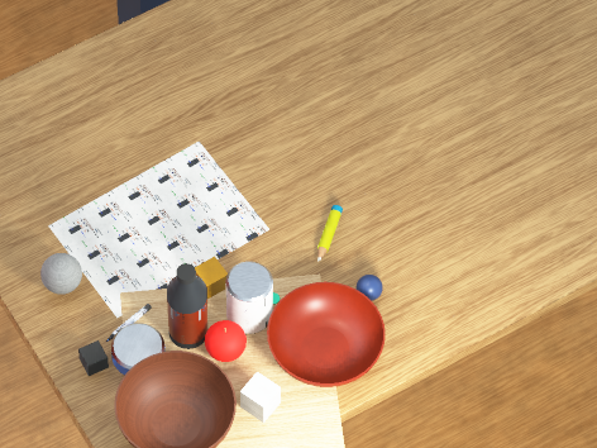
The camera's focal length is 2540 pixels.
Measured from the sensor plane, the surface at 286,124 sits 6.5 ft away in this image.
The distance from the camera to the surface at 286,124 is 6.5 ft.
